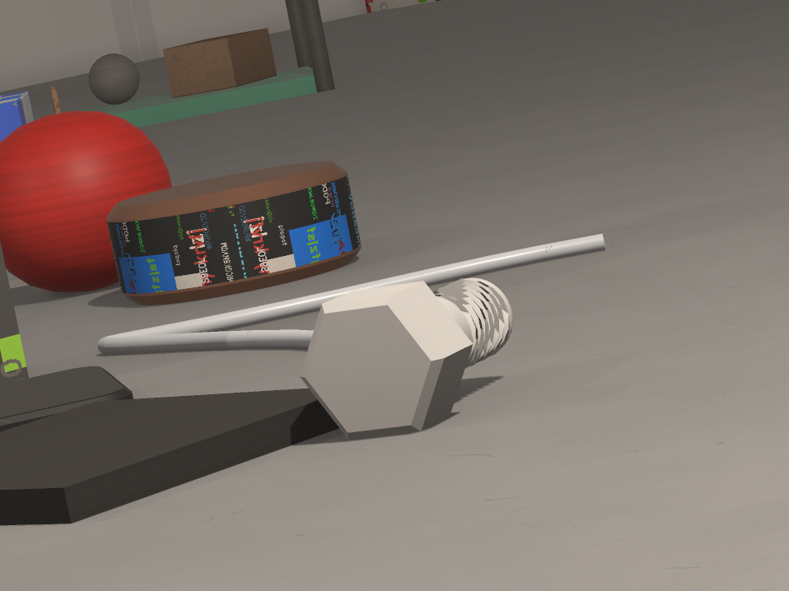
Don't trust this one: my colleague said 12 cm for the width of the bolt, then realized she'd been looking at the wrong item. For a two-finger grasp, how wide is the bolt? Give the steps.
Depth ≈ 69.7 cm
Edges: (397, 285), (418, 432)
Apparent size = sqrt((418 - 397)^2 + (432 - 285)^2) = 148 px
Focal length ≈ 3160 px
Physical size = depth * apparent size / focal length = 69.7 * 148 / 3160 = 3.3 cm
